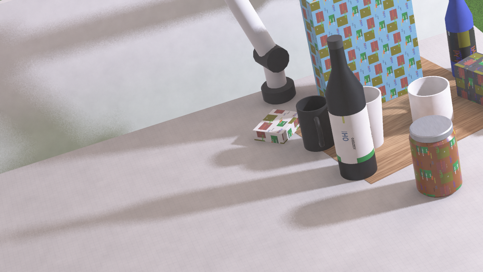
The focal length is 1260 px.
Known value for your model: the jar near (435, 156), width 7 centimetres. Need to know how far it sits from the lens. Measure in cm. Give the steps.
Real span = 7.0 cm (as stated)
Edges: (412, 159), (458, 153)
Span in pixels = √((458 − 412)² + (159 − 153)²) = 46 px
Distance from the camera = focal length × real span ÷ span in pixels = 1260 × 7.0 ÷ 46 = 191.7 cm
